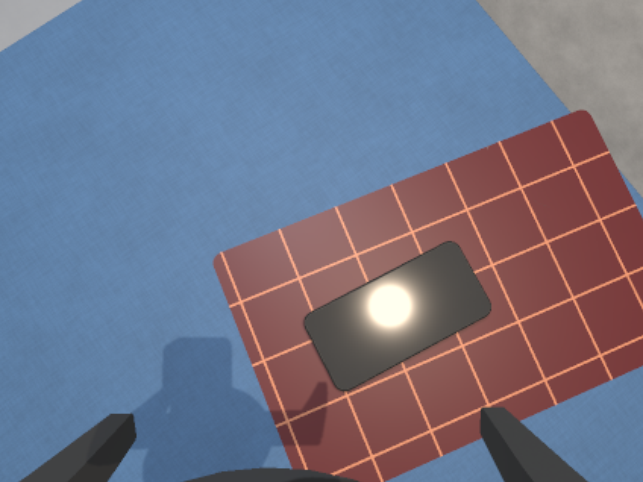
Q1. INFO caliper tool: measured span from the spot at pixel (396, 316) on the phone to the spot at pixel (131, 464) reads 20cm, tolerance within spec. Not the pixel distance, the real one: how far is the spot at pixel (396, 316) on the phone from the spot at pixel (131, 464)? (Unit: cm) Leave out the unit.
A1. 20

